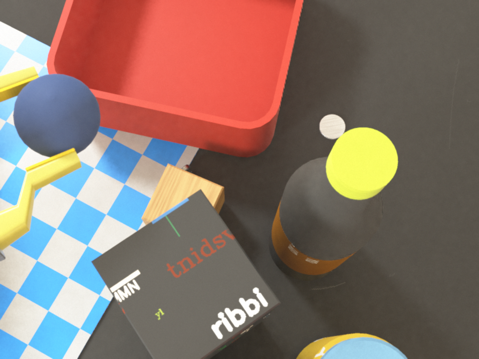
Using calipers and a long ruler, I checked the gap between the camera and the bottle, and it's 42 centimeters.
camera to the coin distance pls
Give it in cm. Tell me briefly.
69.6 centimeters from the camera.

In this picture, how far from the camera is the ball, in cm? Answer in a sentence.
It's 36.7 centimeters away.

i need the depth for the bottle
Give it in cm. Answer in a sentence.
It's 42 centimeters away.

